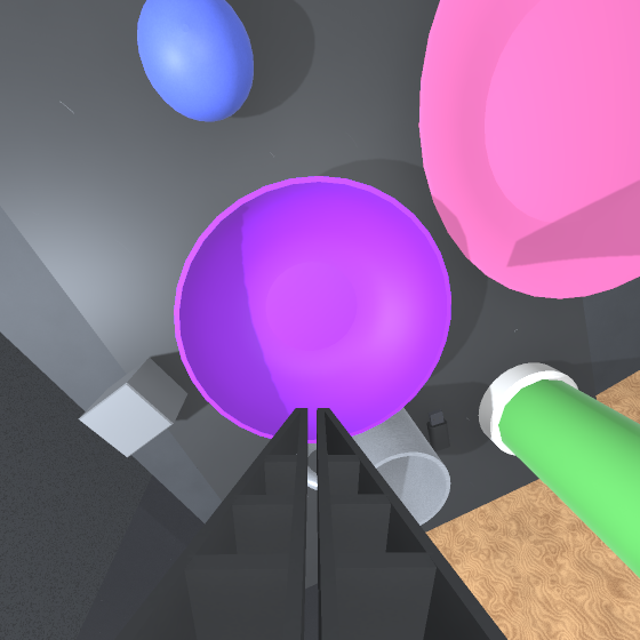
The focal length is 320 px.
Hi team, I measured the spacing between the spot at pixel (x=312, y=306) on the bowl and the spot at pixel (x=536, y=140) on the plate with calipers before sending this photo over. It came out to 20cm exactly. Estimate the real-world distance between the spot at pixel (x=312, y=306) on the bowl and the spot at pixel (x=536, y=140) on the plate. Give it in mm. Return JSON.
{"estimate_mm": 200}
